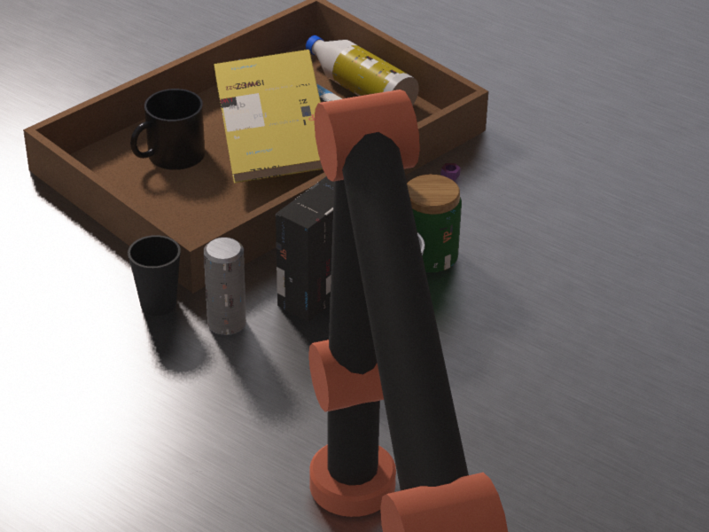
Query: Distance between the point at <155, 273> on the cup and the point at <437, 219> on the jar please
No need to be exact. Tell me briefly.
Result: They're about 40 centimetres apart.
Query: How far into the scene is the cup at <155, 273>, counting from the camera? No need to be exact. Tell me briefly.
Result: Roughly 228 centimetres.
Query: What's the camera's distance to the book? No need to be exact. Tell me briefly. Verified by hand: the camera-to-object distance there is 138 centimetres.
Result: Depth: 138 centimetres.
